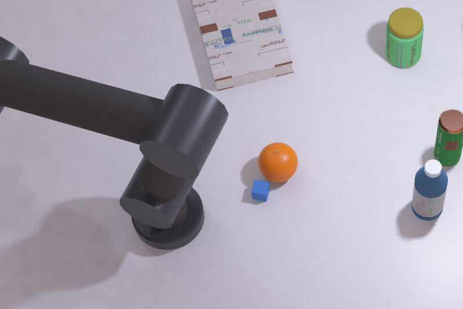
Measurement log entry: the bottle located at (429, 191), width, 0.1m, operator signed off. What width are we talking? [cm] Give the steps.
Actual span ~ 10.0 cm (from the question)
There's nothing to calculate: the width is 10.0 cm.
